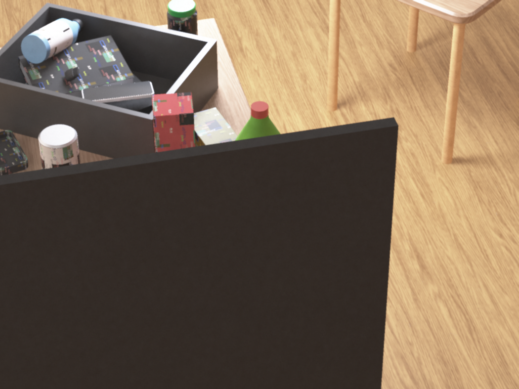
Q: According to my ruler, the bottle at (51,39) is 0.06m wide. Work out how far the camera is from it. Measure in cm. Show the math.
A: Actual size ≈ 6.0 cm, as given
Opposite edges: (46, 25), (59, 51)
Size in the image = √((59 − 46)² + (51 − 25)²) = 29 px
Focal length ≈ 1440 px
Depth = focal length × actual size ÷ size in the image = 1440 × 6.0 ÷ 29 = 297.9 cm
